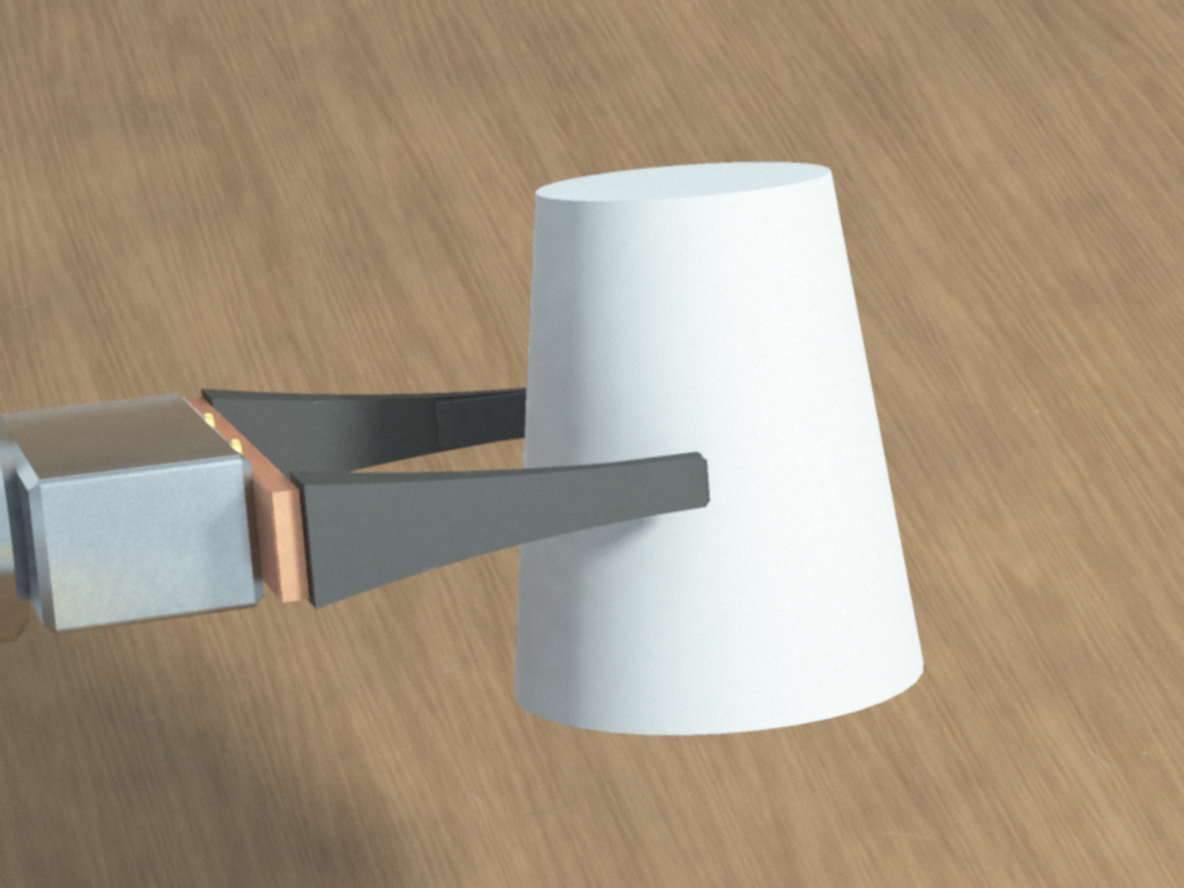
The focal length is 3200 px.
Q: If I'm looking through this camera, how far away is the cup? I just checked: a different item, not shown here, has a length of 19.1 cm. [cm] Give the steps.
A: Real span ≈ 12.4 cm
Edges: (684, 165), (721, 732)
Apparent span = √((721 − 684)² + (732 − 165)²) = 568 px
Depth = focal length × real span / apparent span = 3200 × 12.4 / 568 = 69.9 cm
